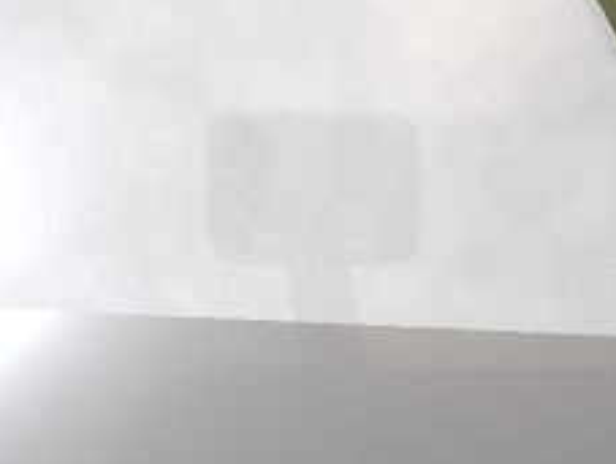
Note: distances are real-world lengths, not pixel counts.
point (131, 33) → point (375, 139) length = 2.7 inches
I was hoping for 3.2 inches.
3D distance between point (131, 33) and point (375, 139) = 2.7 inches
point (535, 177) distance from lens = 8.3 inches
